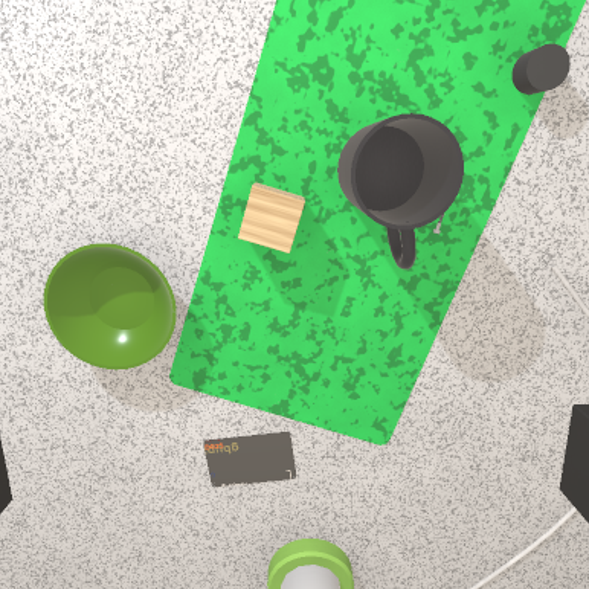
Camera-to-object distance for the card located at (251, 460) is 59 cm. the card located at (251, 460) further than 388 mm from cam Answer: yes
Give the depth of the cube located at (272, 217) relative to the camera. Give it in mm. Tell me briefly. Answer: 458 mm from the camera.
